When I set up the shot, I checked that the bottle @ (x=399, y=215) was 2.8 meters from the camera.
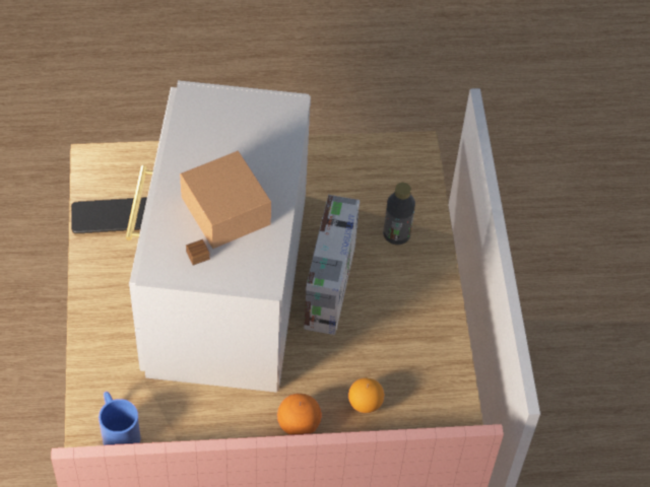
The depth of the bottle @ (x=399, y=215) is 2.8 meters.
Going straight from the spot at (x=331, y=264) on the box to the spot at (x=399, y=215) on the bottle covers 0.2 meters.
